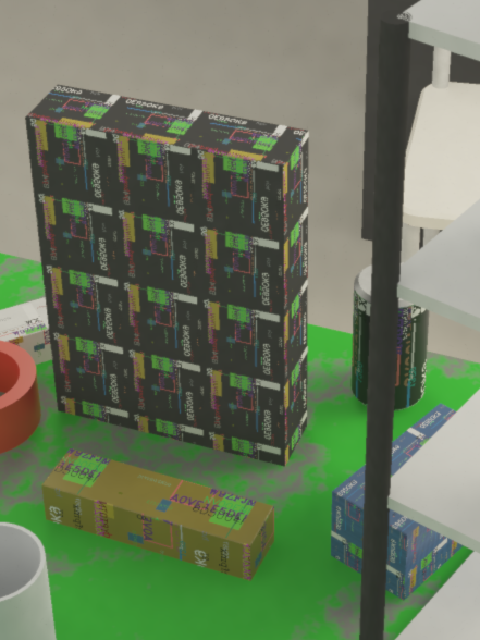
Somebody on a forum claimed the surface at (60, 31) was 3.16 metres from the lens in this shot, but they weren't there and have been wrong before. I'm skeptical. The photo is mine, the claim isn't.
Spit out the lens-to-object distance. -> 3.93 metres
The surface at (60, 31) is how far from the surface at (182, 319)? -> 2.73 metres
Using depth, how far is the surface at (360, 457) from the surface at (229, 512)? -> 0.16 metres
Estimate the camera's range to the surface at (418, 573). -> 1.26 metres
